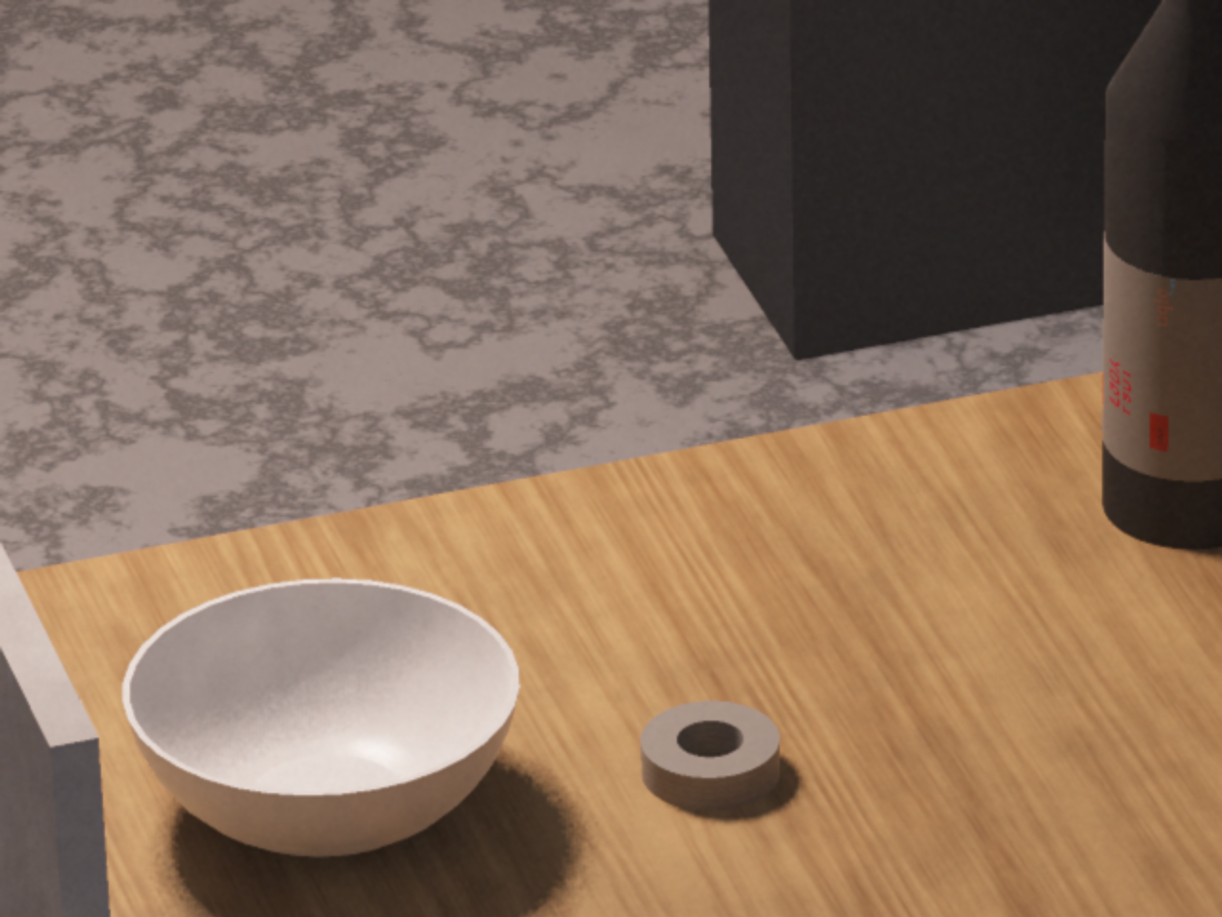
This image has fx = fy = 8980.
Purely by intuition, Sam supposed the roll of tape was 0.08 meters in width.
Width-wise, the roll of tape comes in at 0.06 meters.
